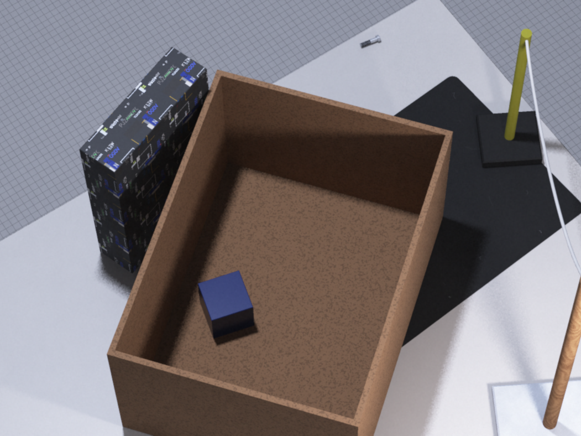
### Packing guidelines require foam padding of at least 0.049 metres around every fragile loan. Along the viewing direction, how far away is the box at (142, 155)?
2.4 metres.

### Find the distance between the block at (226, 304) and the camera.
2.5 metres.

